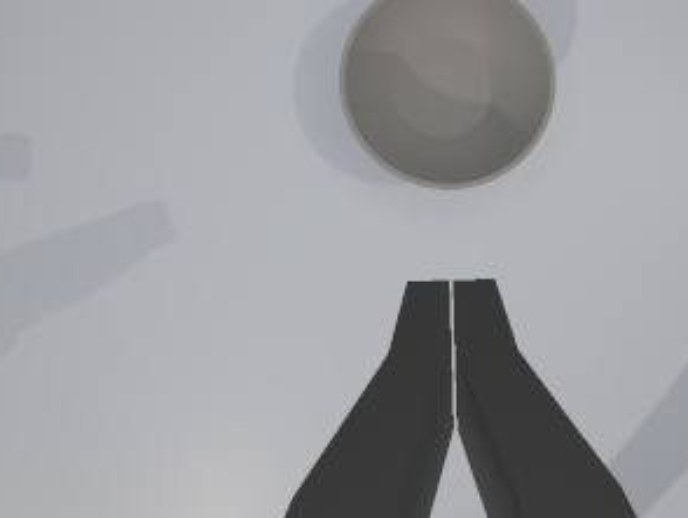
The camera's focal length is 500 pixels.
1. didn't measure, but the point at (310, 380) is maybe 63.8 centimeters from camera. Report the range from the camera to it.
31.9 centimeters.
